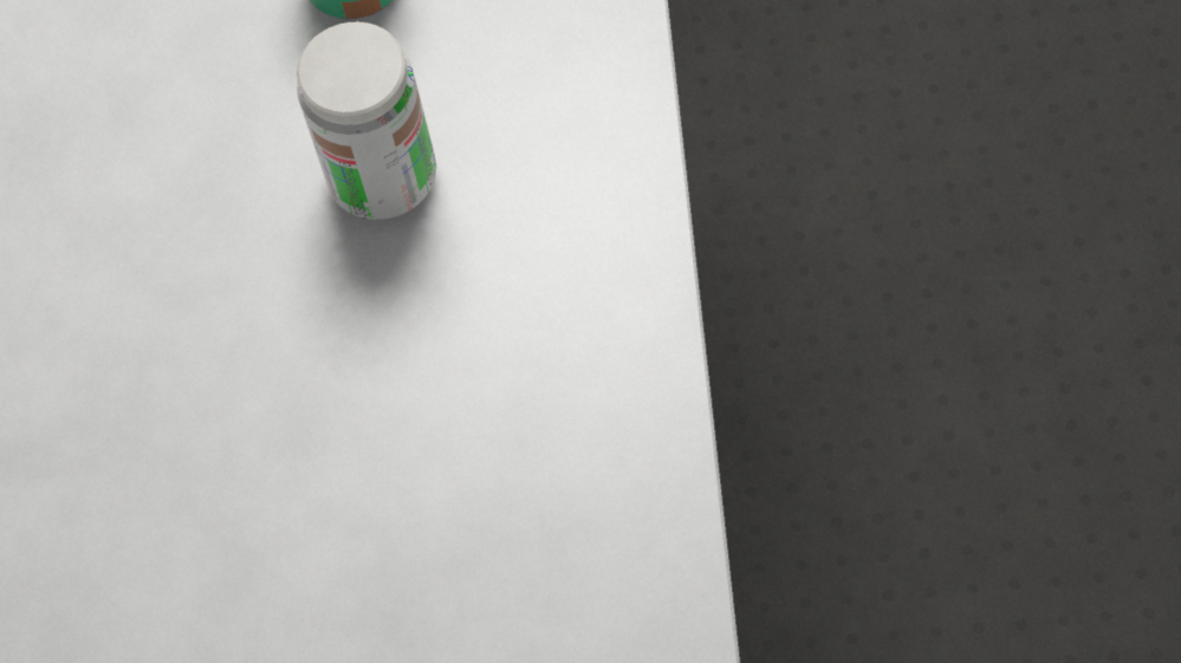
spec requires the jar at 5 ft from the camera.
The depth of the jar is 5.6 ft.
